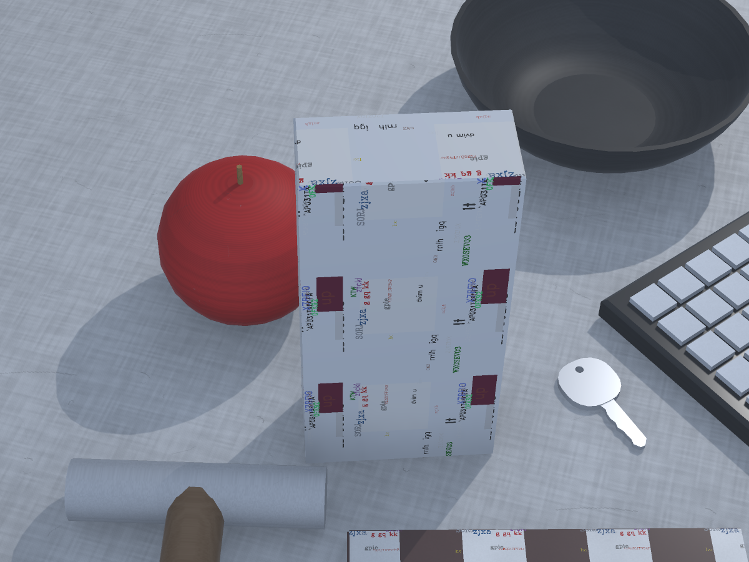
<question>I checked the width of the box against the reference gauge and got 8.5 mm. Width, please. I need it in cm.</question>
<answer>That 8.5 mm doesn't fit this picture. I'd estimate 8.5 cm.</answer>
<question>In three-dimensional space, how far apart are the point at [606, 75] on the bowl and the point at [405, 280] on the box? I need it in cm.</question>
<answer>roughly 31.5 cm</answer>
